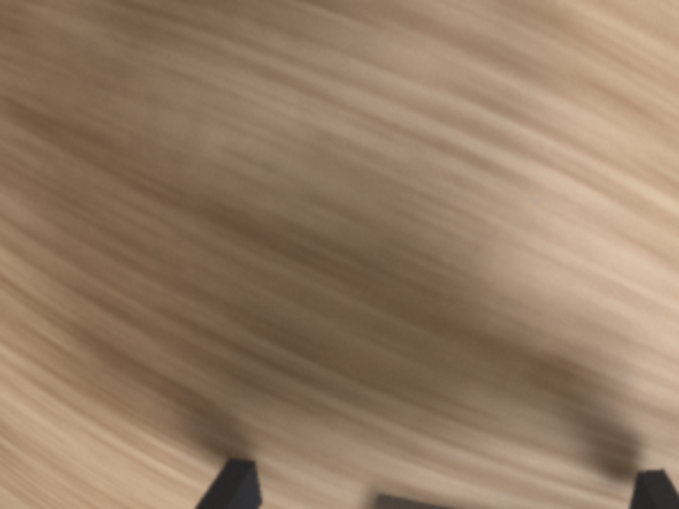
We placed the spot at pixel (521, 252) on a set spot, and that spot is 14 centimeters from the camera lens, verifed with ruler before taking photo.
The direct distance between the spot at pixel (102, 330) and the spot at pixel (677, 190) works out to 20 centimeters.
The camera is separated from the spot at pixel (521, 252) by 14 centimeters.
